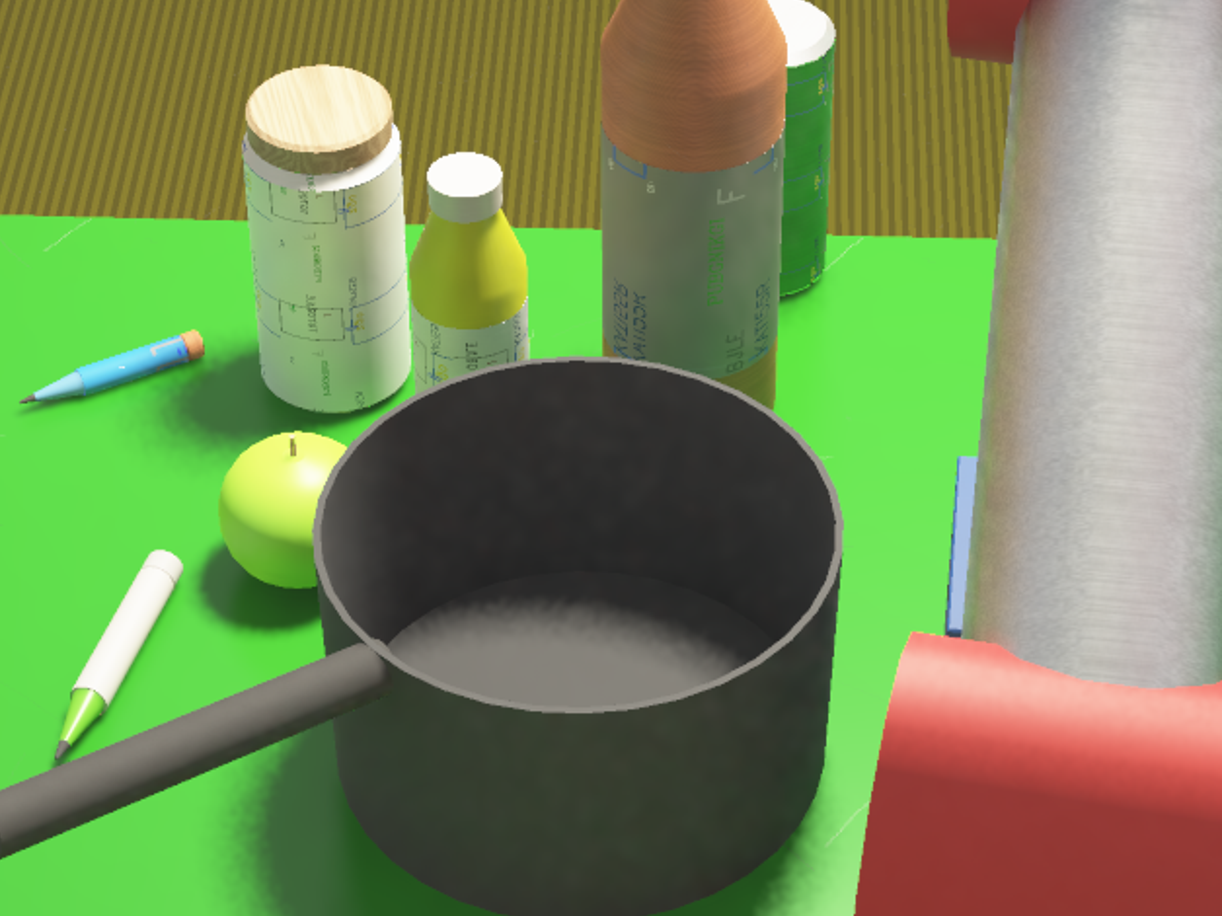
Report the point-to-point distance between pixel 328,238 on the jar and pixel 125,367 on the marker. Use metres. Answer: 0.13 meters
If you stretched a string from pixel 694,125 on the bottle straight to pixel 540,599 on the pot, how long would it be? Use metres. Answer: 0.21 meters
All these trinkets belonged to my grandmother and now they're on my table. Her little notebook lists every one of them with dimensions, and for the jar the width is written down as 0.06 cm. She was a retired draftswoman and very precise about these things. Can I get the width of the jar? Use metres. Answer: That 0.06 cm doesn't fit this picture. I'd estimate 0.06 meters.
